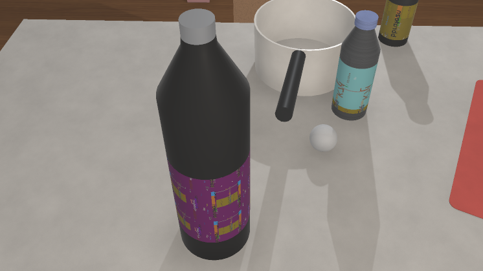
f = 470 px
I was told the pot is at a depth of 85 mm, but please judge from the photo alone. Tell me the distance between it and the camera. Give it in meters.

0.878 m

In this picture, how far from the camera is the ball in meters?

0.655 m

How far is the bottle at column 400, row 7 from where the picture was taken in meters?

0.812 m

